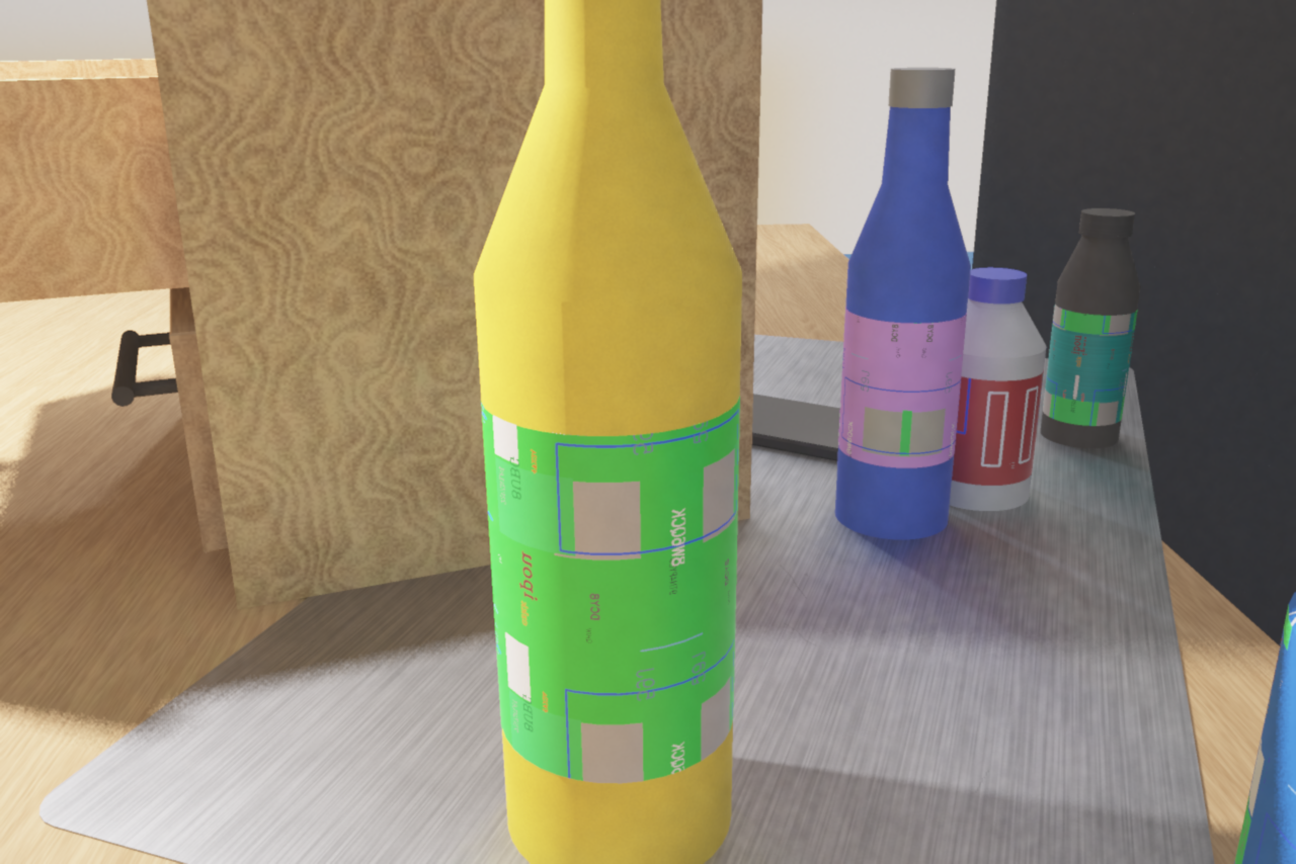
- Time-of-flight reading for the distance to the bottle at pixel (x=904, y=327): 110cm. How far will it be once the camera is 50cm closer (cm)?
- 60cm
